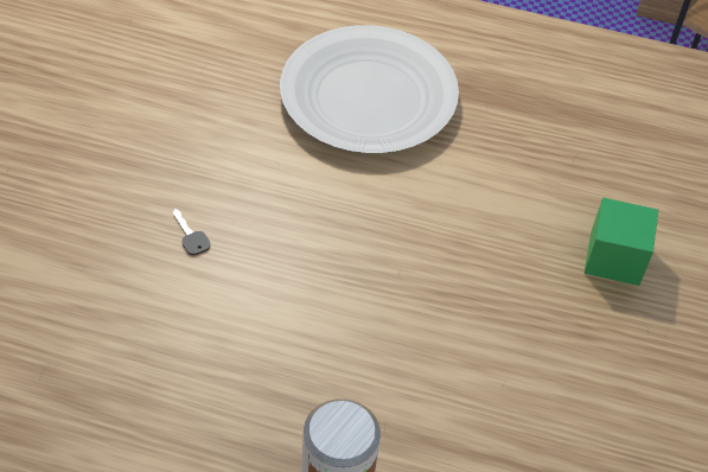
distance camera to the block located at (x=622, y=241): 103.6 cm
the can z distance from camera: 81.5 cm
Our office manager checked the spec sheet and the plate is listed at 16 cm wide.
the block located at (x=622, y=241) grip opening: 4.9 cm
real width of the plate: 16 cm
